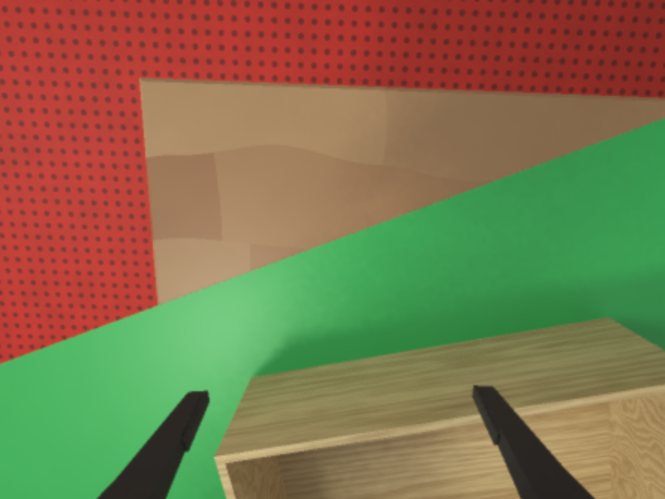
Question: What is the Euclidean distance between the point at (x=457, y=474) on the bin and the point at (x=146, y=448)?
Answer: 24.9 cm.

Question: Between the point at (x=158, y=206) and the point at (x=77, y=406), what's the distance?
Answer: 14.8 cm.

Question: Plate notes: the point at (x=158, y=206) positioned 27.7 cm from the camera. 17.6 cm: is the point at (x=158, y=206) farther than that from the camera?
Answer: Yes.

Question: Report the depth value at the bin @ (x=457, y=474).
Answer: 29.7 cm.

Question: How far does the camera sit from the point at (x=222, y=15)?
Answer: 90.7 cm.

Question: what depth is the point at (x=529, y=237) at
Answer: 27 cm.

